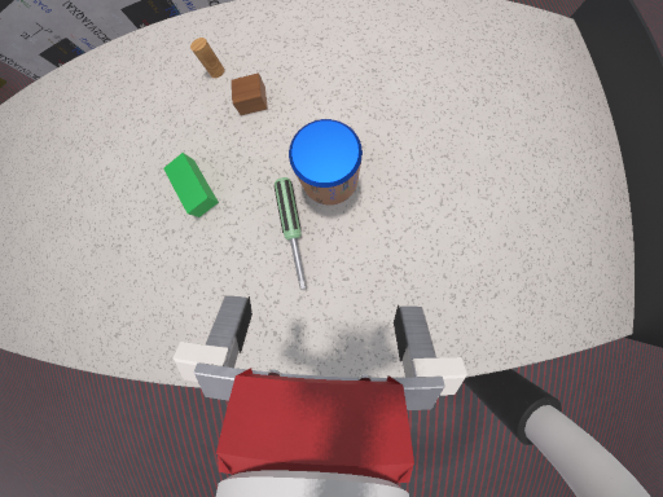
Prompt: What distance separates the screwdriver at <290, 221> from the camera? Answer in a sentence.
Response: Measured from the camera, the screwdriver at <290, 221> is 386 millimeters away.

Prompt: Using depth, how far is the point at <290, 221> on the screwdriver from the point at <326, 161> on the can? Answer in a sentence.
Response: Taking depth into account, the point at <290, 221> on the screwdriver and the point at <326, 161> on the can are 112 millimeters apart.

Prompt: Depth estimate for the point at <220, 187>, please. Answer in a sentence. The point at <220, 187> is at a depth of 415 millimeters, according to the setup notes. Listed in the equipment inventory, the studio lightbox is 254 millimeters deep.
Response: The camera sees the point at <220, 187> at a depth of 415 millimeters.

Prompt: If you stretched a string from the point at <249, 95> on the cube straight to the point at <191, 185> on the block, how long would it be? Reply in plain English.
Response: Straight-line distance, the point at <249, 95> on the cube to the point at <191, 185> on the block: 144 millimeters.

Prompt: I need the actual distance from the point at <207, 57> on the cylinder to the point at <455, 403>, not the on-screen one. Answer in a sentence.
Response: The direct distance between the point at <207, 57> on the cylinder and the point at <455, 403> works out to 1435 millimeters.

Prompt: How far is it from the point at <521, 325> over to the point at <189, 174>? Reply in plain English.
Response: Straight-line distance, the point at <521, 325> to the point at <189, 174>: 511 millimeters.

